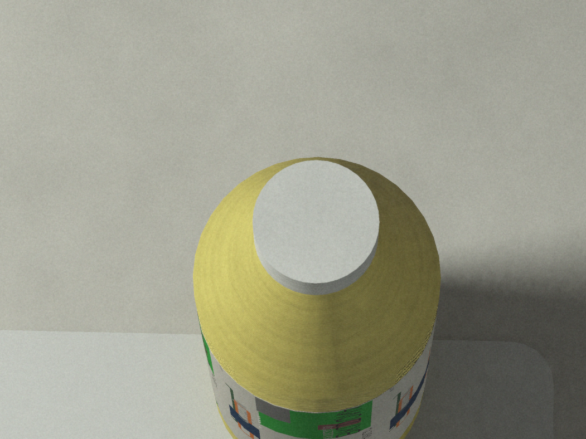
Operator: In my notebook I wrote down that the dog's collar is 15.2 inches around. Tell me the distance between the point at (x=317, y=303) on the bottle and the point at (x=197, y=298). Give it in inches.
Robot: 1.8 inches.
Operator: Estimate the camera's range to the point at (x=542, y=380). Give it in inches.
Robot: 35.5 inches.
